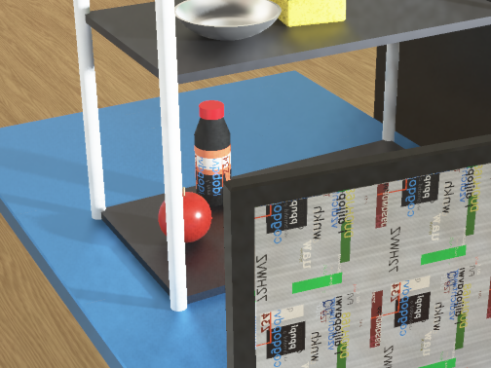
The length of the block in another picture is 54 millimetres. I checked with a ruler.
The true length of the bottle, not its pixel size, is 132 millimetres.
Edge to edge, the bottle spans 42 millimetres.
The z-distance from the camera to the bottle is 1263 millimetres.
